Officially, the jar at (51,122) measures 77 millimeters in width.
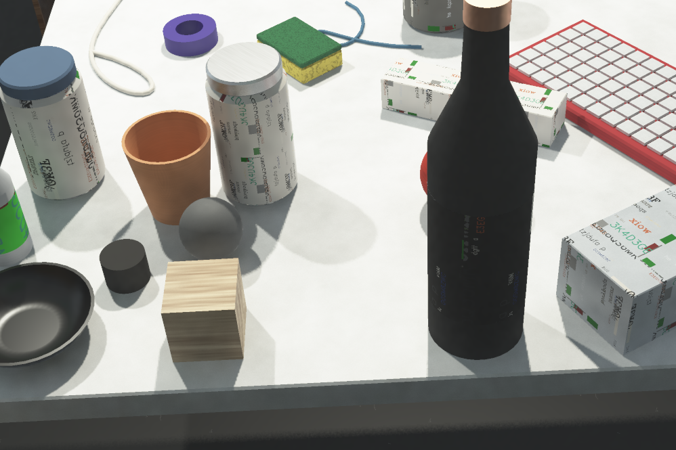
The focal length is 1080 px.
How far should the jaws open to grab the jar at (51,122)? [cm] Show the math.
Physical size = 7.7 cm (your figure)
There's nothing to calculate: the width is 7.7 cm.
